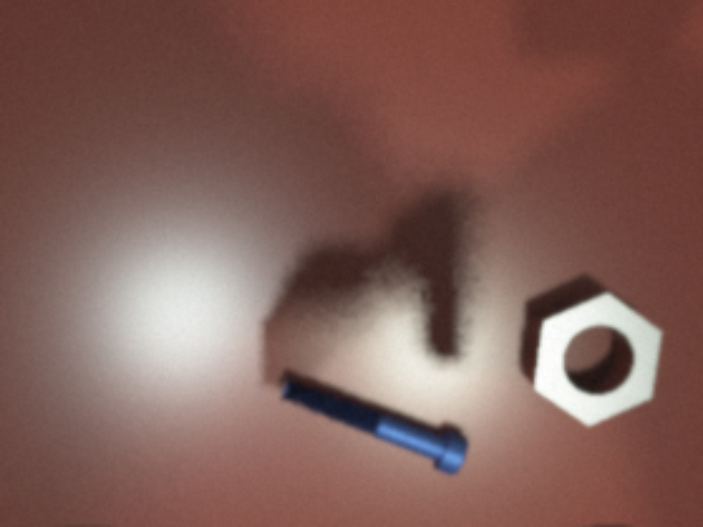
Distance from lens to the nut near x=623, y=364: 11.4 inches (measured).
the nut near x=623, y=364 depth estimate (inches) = 11.4
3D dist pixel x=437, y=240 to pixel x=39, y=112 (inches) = 5.9
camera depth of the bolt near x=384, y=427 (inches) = 11.4
